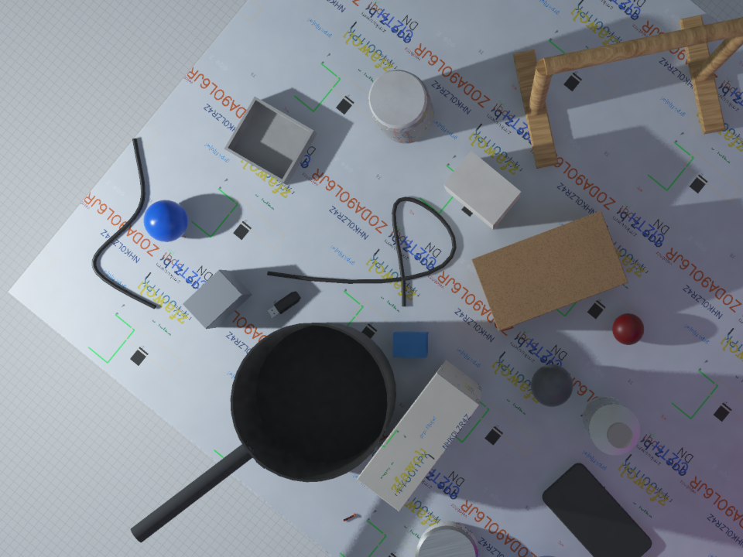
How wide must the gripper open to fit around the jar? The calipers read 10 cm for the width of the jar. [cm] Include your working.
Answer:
Real size: about 10.0 cm (given)
So the width is 10.0 cm.
